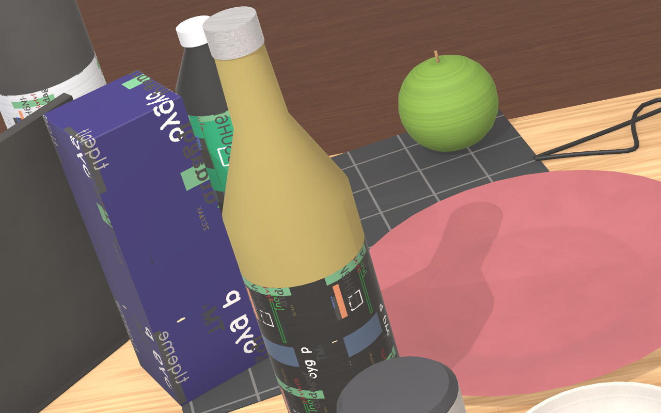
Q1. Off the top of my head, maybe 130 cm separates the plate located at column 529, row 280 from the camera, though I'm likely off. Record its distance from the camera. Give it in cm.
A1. 106.2 centimetres

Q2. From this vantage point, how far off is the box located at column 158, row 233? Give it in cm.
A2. 99.2 centimetres

